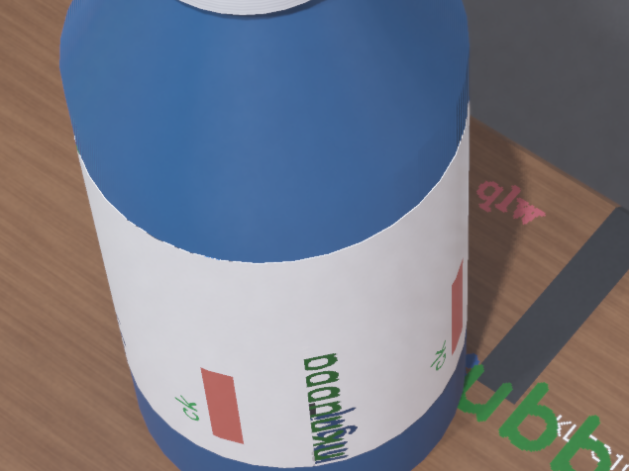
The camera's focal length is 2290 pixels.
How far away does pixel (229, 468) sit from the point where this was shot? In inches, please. 13.9
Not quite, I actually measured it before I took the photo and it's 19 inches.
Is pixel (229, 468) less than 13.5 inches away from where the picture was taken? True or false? False.
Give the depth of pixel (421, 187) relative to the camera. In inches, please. 16.3
